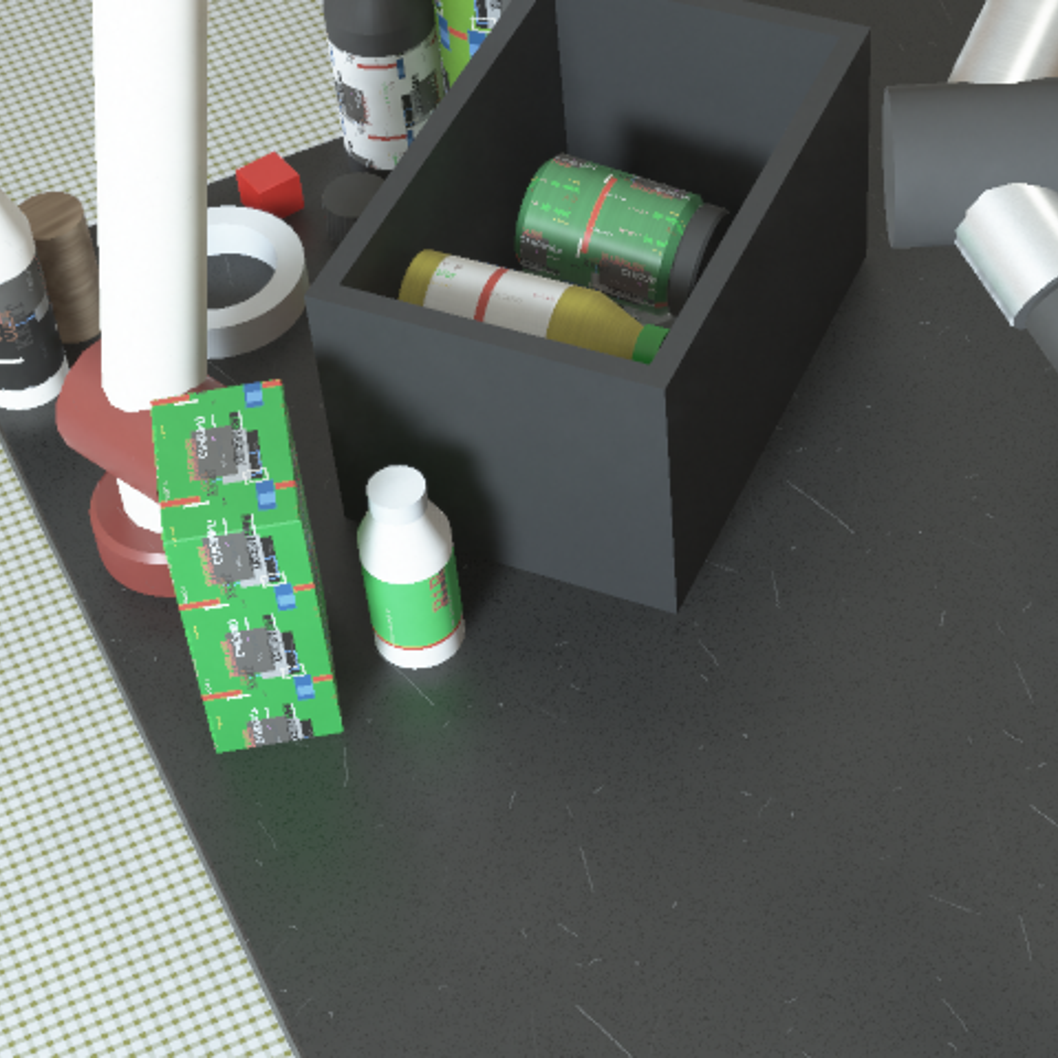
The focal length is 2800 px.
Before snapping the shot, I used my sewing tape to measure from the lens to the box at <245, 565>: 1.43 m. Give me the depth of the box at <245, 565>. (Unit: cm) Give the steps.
Distance = 143.0 cm (given)
So the depth is 143.0 cm.
